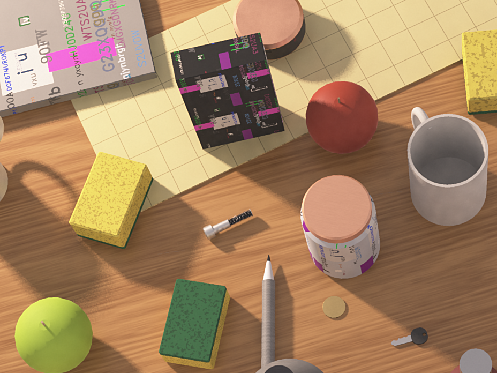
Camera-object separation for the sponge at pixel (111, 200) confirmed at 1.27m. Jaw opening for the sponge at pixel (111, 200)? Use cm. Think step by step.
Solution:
Depth = 127.0 cm (from the question)
Opposite edges: (83, 188), (140, 211)
Apparent size = sqrt((140 - 83)^2 + (211 - 188)^2) = 61 px
Focal length ≈ 1420 px
True size = depth * apparent size / focal length = 127.0 * 61 / 1420 = 5.5 cm
